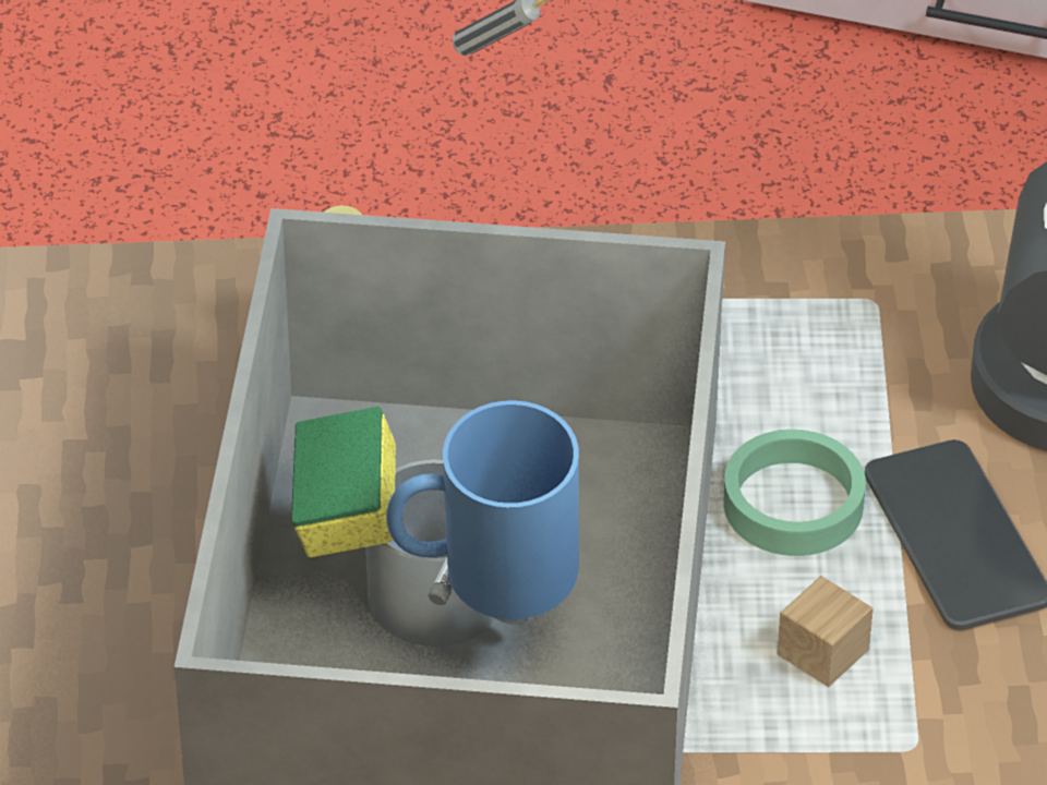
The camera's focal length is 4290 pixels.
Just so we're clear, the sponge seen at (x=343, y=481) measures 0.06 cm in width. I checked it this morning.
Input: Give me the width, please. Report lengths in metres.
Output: That 0.06 cm doesn't fit this picture. I'd estimate 0.06 m.
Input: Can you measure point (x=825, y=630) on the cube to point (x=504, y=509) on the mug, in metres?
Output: around 0.26 m
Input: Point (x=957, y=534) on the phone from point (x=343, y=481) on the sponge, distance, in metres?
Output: around 0.42 m
